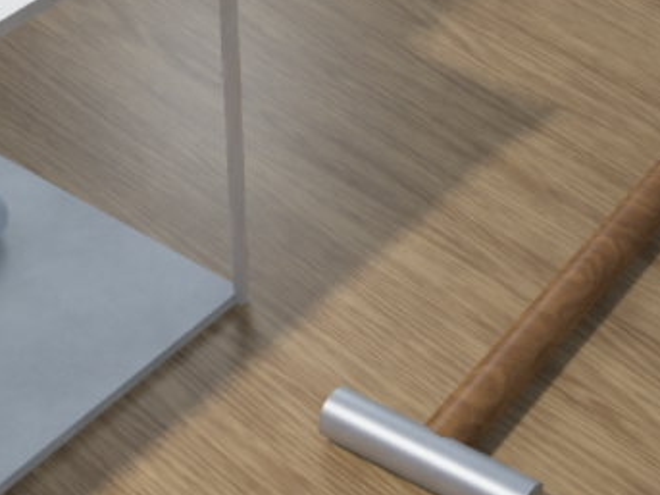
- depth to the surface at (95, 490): 834 mm
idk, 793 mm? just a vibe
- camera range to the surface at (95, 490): 834 mm
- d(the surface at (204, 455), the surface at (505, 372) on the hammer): 152 mm
